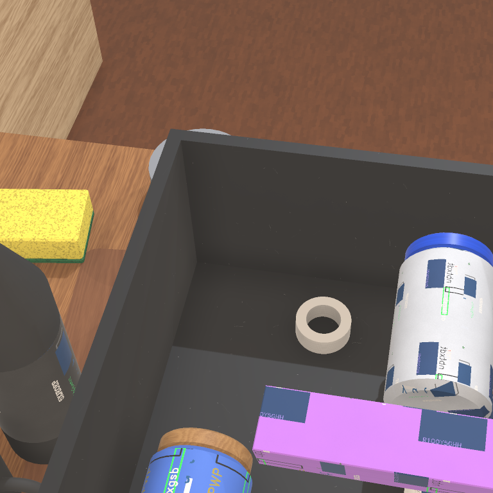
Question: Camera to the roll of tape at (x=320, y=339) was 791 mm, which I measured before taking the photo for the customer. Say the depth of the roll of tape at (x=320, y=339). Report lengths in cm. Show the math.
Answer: Depth = 79.1 cm (your figure)
So the depth is 79.1 cm.
